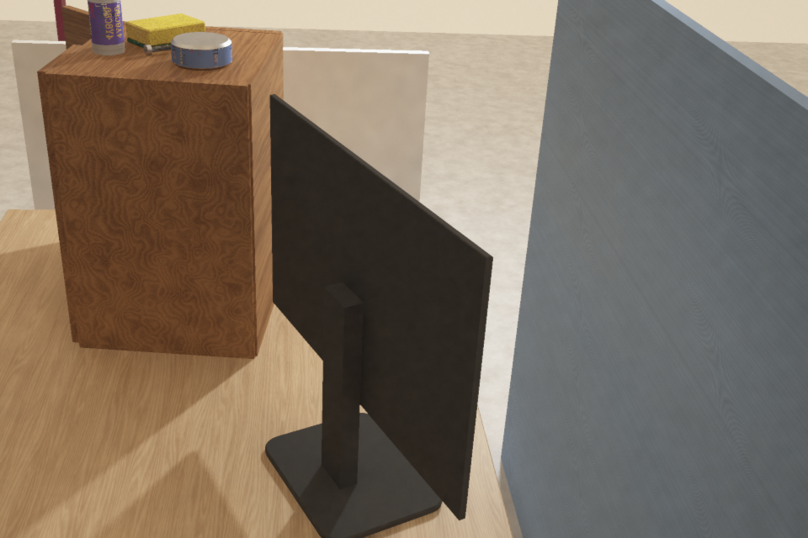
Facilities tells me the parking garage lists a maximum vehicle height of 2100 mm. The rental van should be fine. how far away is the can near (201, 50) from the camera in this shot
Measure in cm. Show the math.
Actual size ≈ 8.3 cm
Endpoints: (171, 51), (231, 51)
Apparent size = 231 - 171 = 60 px
Focal length ≈ 960 px
Depth = focal length × actual size / apparent size = 960 × 8.3 / 60 = 132.8 cm
